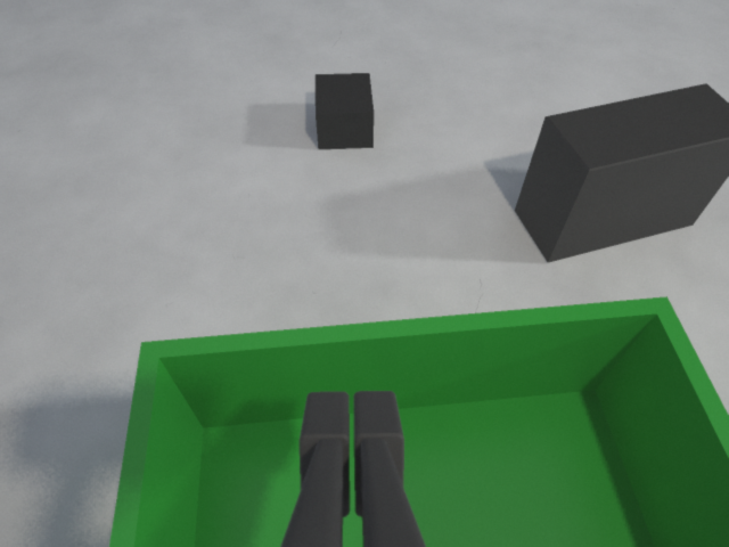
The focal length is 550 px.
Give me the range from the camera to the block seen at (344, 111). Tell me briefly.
Its depth is about 349mm.
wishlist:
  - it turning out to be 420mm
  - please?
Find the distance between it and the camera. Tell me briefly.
About 349mm.
